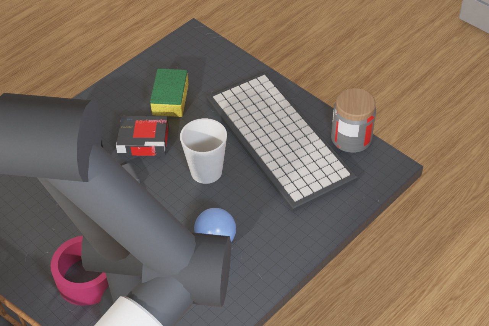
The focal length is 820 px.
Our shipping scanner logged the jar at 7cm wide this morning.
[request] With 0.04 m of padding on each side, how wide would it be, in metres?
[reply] 0.15
